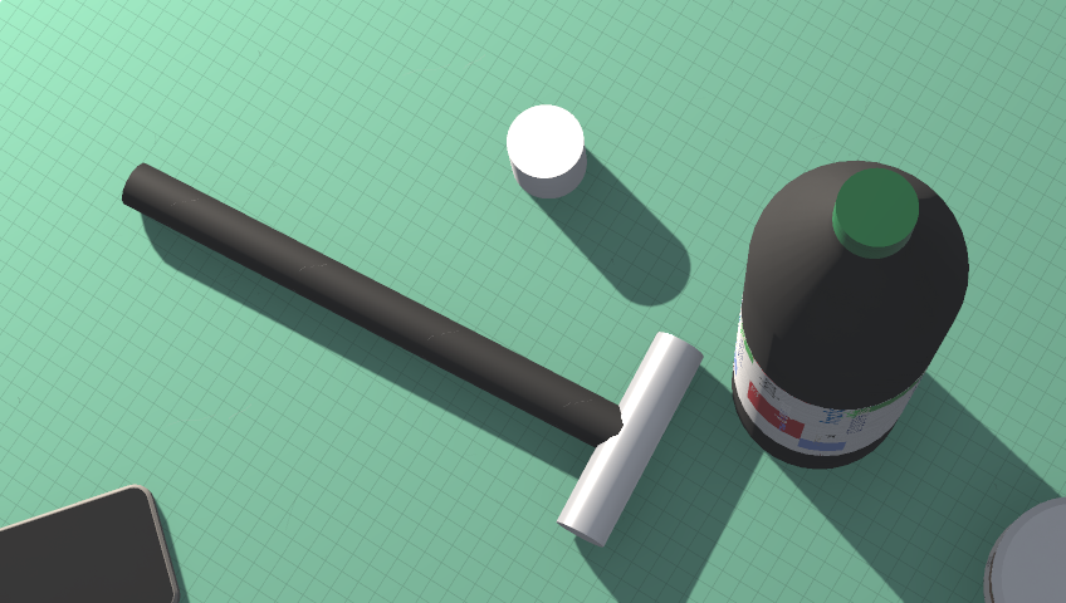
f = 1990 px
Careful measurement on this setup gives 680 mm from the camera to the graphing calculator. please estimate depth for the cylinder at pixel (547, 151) 1025 mm
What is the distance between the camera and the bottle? 761 mm
